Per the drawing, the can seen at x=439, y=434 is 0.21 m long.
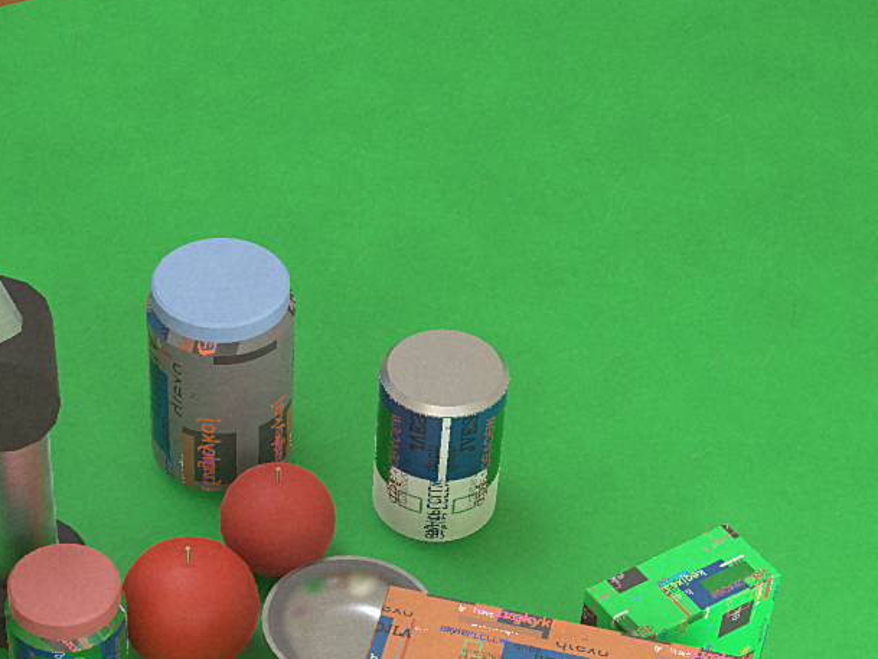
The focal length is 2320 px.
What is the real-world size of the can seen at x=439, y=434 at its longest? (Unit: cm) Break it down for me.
Actual span = 21.0 cm (as stated)
So the length is 21.0 cm.
